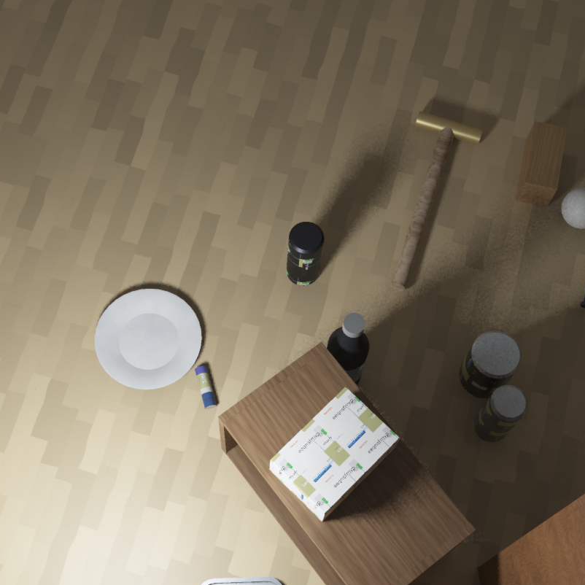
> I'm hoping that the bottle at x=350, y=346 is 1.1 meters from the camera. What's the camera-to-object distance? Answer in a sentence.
It's 1.5 meters away.
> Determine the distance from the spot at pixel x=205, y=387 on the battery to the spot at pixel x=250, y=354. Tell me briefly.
About 0.09 meters, straight-line.
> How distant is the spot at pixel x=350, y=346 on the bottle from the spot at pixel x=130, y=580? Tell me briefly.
Roughly 0.47 meters.
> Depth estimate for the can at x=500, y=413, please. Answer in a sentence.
It's 1.52 meters away.
